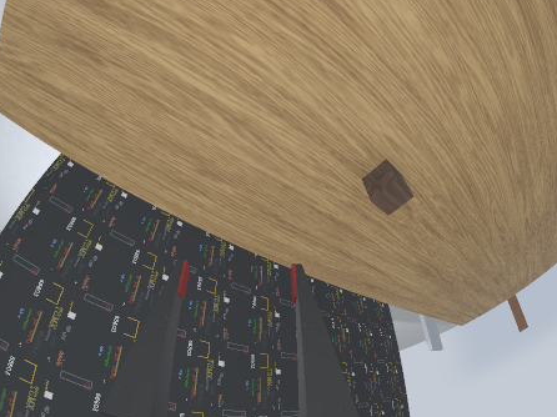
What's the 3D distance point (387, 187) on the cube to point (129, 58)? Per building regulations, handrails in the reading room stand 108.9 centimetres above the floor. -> It comes to 25.2 centimetres.
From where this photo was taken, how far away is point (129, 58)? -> The camera is 16.3 centimetres from point (129, 58).
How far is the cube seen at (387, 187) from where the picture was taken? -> Its depth is about 23.3 centimetres.
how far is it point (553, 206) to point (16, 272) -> Just about 107.5 centimetres.
